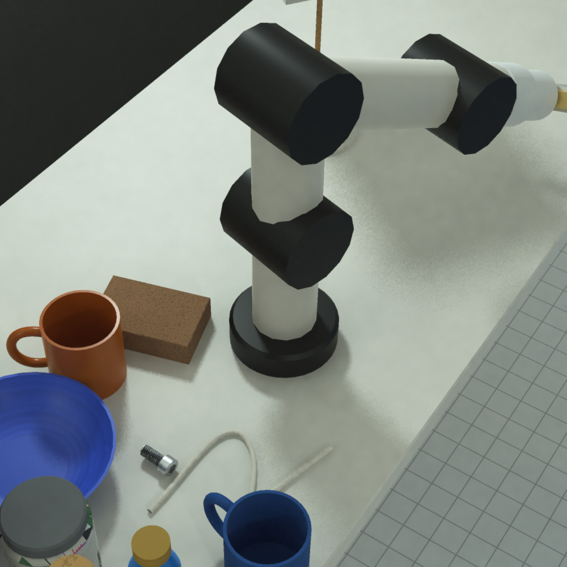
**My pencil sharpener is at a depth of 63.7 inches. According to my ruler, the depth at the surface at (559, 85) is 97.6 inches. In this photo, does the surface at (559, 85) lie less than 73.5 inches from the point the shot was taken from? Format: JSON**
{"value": false}

